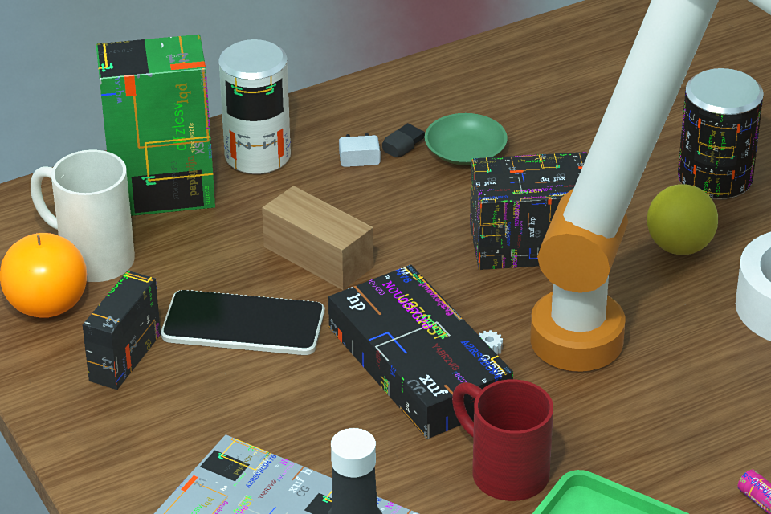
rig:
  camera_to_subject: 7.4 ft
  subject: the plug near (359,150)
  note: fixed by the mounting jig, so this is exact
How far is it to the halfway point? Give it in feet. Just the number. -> 3.7
